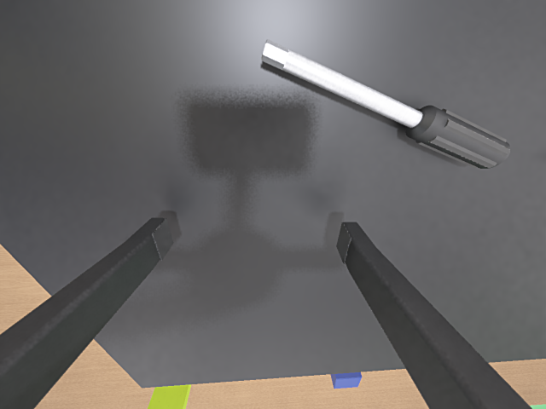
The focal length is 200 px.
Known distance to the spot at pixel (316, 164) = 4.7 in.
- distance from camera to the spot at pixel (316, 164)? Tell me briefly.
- 4.7 in from the camera.
